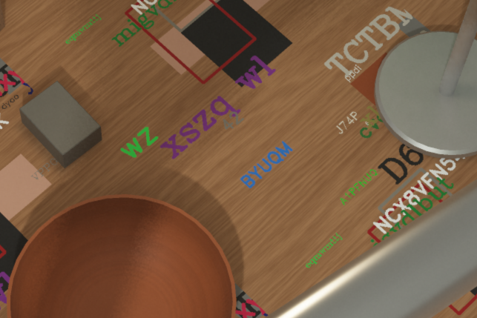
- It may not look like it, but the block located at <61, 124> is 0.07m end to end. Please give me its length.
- 0.07m.
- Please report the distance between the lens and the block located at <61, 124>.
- 1.34m.
